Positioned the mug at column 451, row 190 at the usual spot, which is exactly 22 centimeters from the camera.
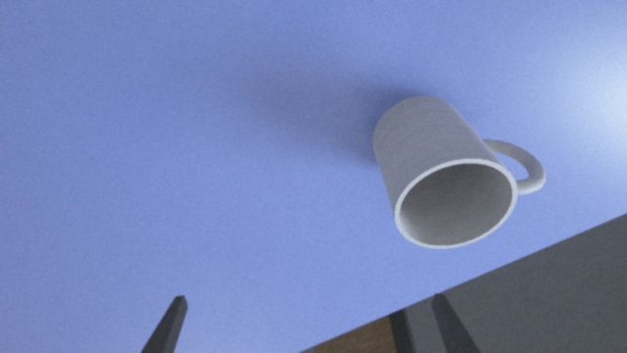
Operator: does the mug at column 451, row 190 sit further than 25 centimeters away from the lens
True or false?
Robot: false
